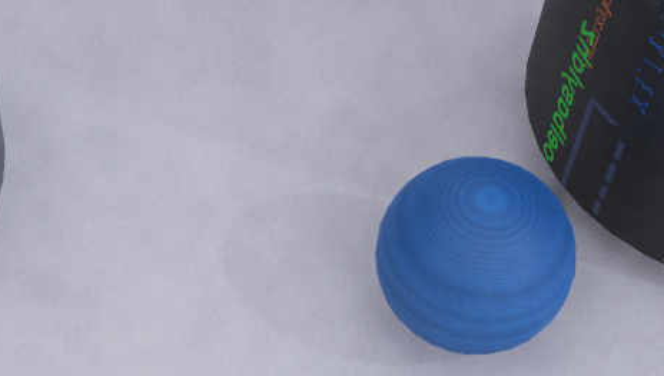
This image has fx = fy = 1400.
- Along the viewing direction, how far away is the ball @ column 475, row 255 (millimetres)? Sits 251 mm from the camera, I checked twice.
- 251 mm
